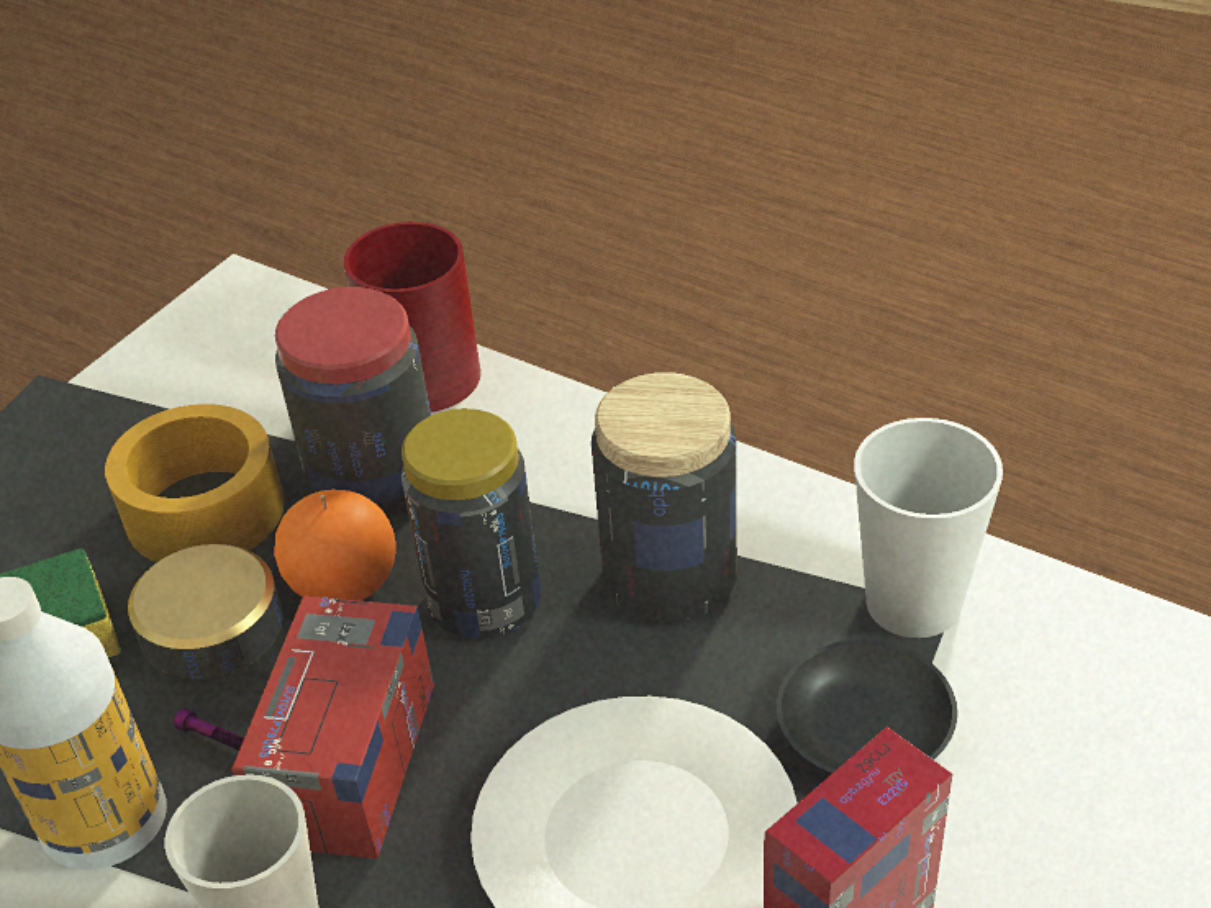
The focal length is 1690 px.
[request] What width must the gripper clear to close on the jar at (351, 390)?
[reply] 83 millimetres.
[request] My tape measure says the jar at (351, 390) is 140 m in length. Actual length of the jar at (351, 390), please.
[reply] About 136 millimetres, going by the photo. Is 140 m a typo?
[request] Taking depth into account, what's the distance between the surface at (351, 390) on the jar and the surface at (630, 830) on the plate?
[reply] 315 millimetres.
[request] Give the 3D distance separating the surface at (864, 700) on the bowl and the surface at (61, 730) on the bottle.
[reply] 431 millimetres.
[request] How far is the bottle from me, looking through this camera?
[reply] 827 millimetres.
